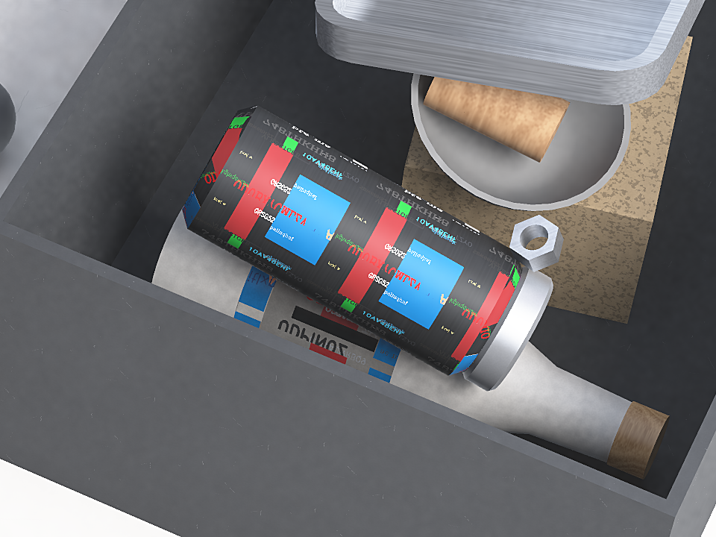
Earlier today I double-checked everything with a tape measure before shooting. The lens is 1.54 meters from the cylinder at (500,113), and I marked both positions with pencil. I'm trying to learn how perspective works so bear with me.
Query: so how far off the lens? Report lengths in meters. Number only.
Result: 1.54
